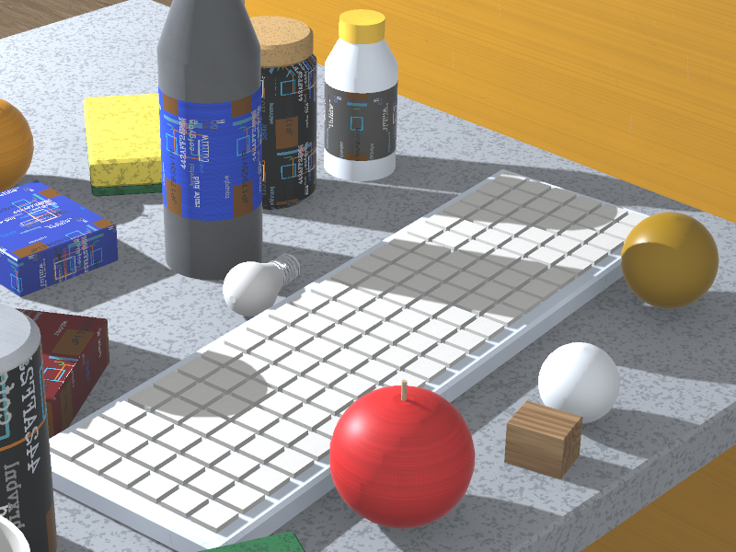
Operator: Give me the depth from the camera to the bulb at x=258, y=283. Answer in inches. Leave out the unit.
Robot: 41
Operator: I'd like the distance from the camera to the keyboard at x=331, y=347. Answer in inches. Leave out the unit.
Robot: 39.2
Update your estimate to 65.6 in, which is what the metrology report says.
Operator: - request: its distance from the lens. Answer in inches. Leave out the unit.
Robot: 65.6
